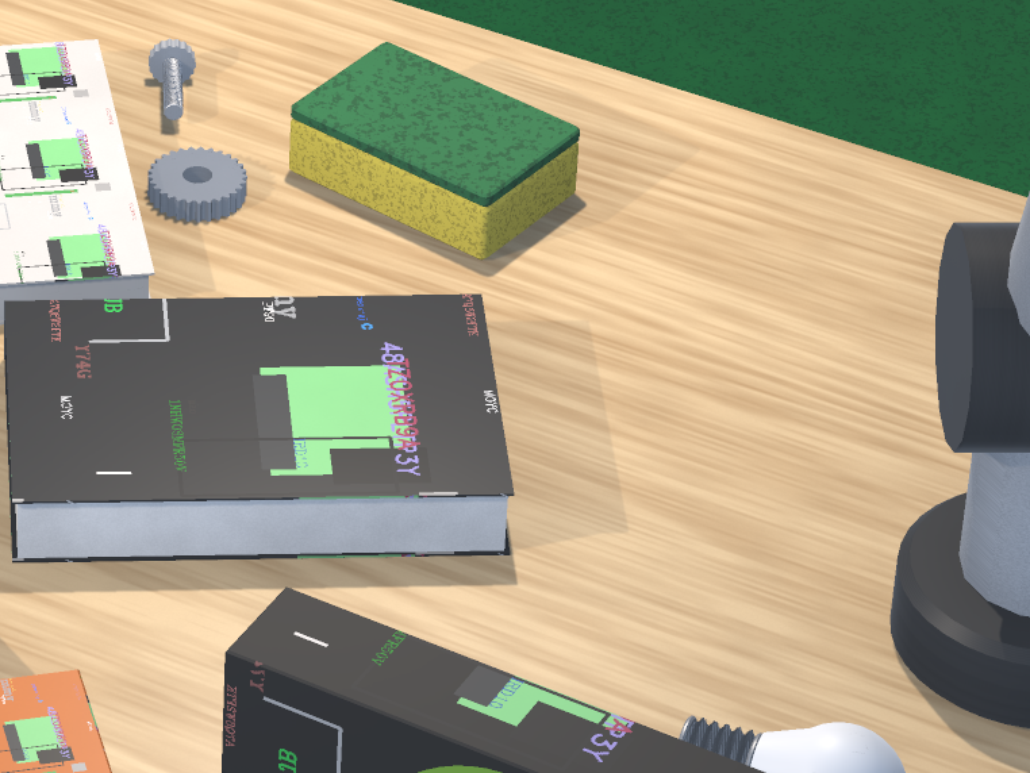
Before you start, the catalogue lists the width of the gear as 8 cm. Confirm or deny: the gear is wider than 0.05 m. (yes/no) Yes
